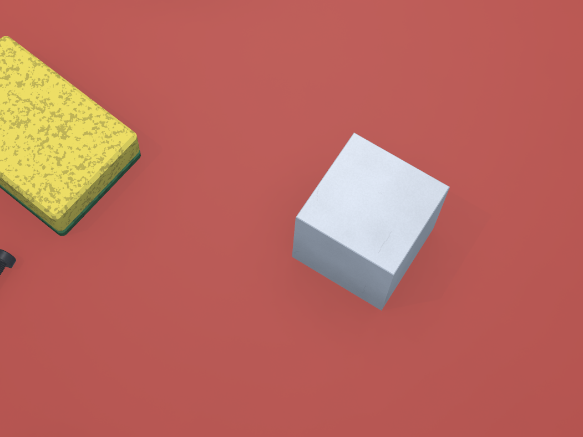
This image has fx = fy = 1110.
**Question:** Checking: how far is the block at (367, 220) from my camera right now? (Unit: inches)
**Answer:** 20.9 in

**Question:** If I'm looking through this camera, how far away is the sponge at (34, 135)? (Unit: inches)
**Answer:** 22.7 in

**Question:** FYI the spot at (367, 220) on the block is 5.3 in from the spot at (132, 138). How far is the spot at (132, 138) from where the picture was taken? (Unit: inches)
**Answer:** 22.7 in

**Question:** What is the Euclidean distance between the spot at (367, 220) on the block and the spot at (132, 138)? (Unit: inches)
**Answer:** 5.3 in

